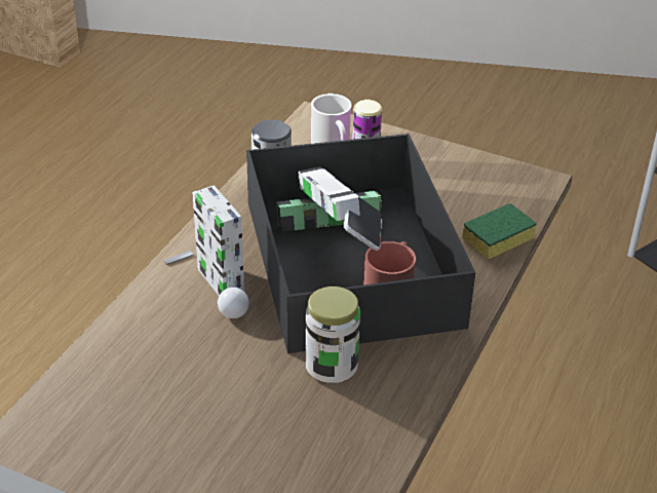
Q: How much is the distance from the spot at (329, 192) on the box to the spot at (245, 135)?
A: ~206 cm
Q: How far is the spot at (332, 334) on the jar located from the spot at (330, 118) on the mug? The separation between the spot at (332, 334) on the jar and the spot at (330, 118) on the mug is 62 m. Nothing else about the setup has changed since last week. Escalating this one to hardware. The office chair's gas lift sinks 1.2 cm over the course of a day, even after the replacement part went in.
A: About 62 cm, going by the photo. Is 62 m a typo?
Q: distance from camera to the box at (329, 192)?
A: ~191 cm
